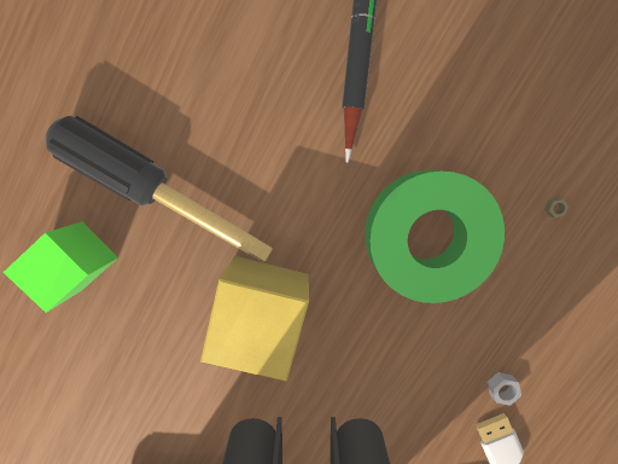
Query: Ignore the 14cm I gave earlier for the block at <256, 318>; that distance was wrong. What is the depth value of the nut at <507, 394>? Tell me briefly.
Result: Estimated at 25cm.
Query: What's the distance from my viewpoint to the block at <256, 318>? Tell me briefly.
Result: About 19cm.
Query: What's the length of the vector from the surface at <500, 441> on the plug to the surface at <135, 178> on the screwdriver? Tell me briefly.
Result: Roughly 27cm in a straight line.
